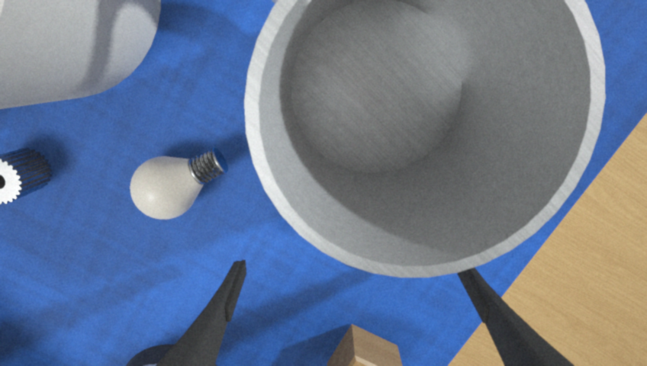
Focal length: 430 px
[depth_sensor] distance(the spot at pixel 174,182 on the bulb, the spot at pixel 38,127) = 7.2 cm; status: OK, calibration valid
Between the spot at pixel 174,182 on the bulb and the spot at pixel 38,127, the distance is 7.2 cm.
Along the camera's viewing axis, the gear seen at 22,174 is 17.4 cm out.
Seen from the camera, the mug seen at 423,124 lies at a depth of 18.2 cm.
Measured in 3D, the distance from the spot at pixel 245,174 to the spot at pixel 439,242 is 10.5 cm.
